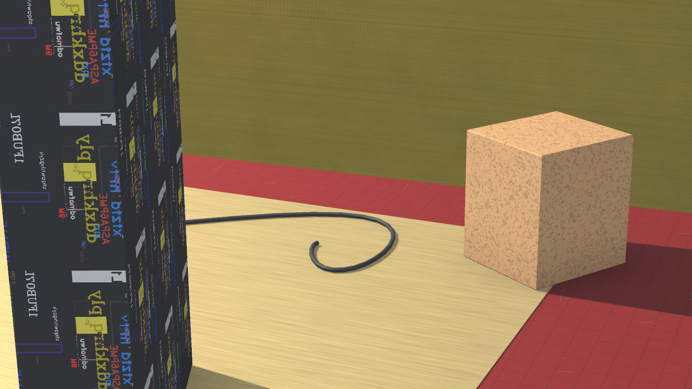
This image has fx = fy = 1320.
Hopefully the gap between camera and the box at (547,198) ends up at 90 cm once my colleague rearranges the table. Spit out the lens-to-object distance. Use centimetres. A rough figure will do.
91

